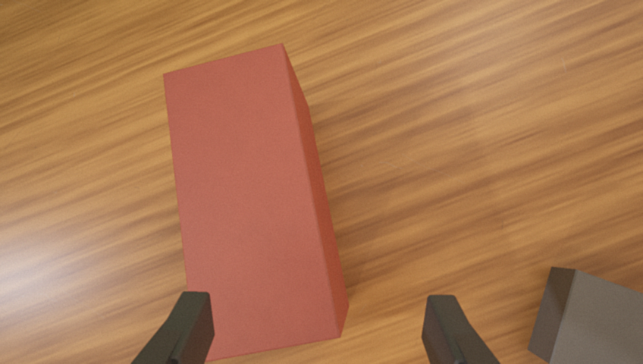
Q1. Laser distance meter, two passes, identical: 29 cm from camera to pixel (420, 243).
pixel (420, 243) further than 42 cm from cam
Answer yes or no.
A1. No

